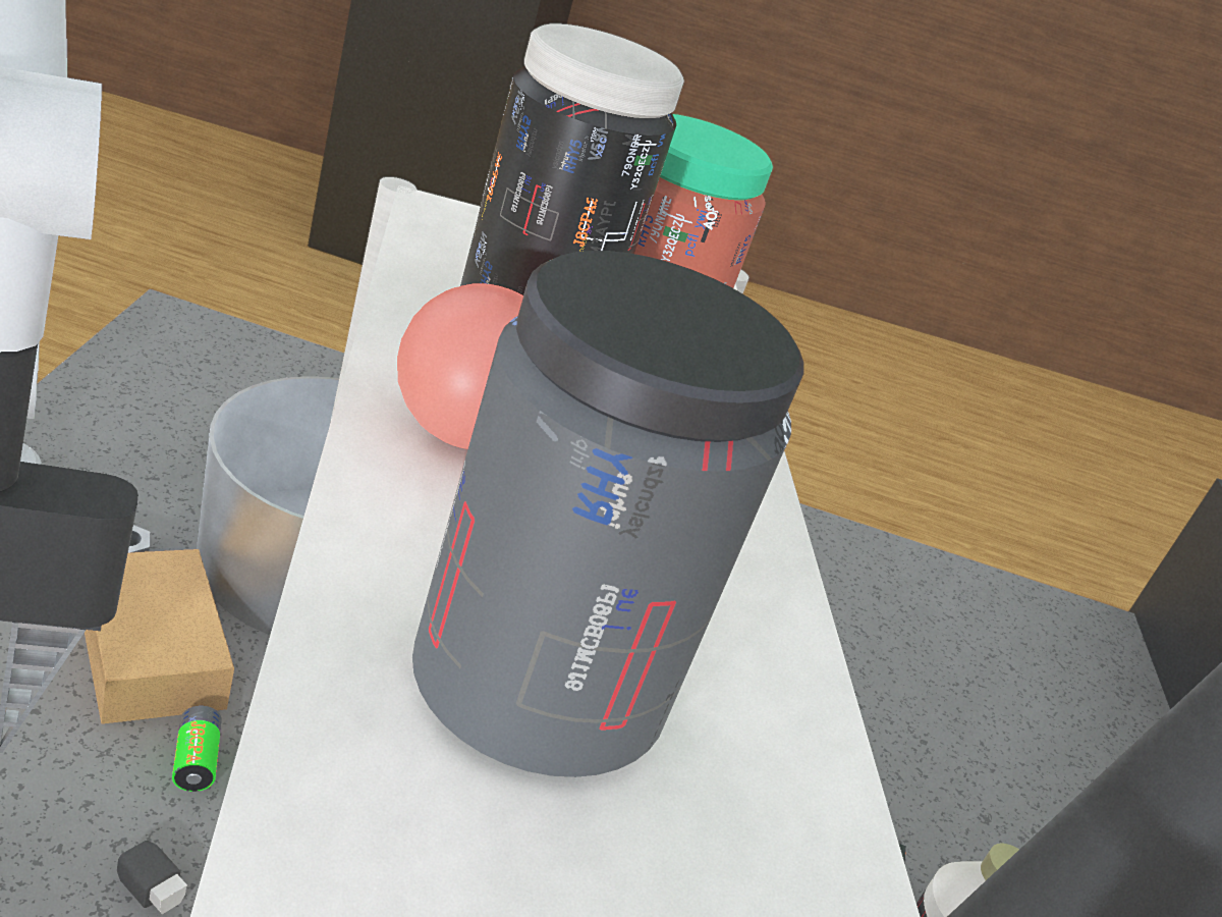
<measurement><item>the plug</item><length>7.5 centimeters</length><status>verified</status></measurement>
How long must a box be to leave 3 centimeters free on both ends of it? Going by the figure you gave, it's 13.5 centimeters.
